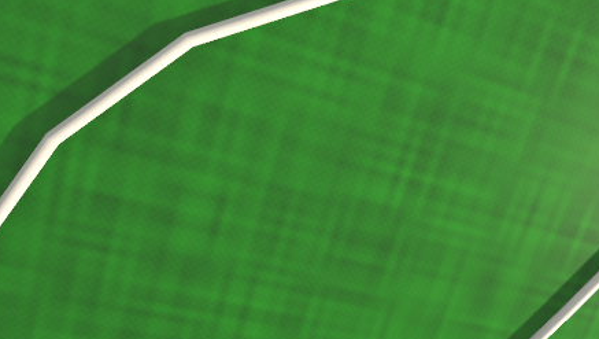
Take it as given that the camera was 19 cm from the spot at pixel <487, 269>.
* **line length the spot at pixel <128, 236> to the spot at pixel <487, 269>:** 11.7 cm.
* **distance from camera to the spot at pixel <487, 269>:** 19 cm.
